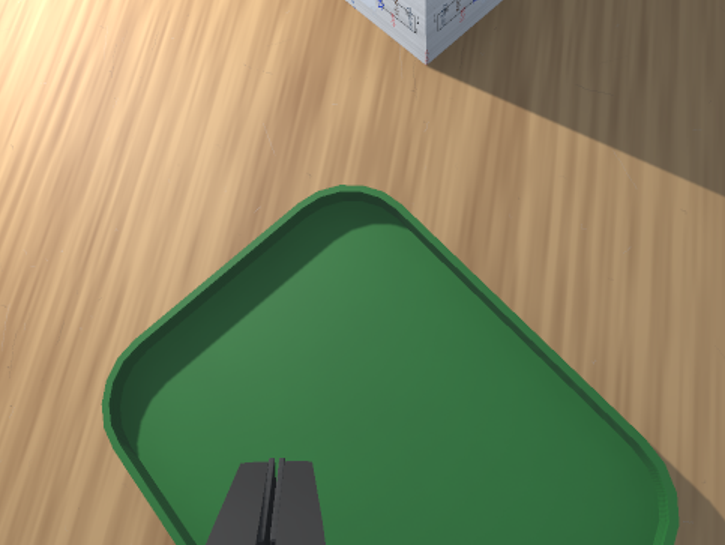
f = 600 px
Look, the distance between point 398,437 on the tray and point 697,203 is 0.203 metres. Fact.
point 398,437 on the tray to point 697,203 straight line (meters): 0.203
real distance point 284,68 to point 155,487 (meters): 0.266
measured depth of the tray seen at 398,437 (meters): 0.303
